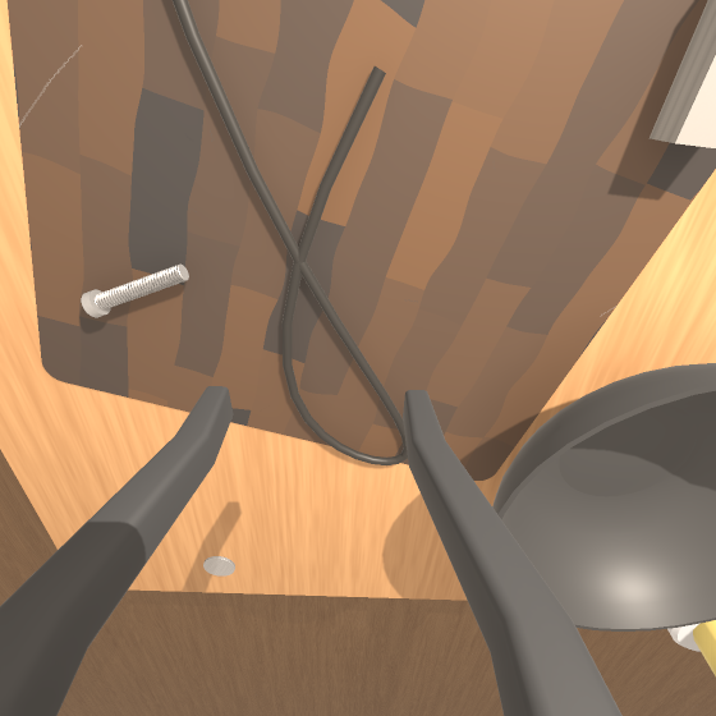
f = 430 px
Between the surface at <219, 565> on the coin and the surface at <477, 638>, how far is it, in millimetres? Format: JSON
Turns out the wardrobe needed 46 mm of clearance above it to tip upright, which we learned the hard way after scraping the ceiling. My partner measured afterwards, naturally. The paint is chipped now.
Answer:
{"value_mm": 2311}
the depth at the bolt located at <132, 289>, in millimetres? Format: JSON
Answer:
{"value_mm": 195}
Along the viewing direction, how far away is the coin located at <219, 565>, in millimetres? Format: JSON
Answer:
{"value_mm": 327}
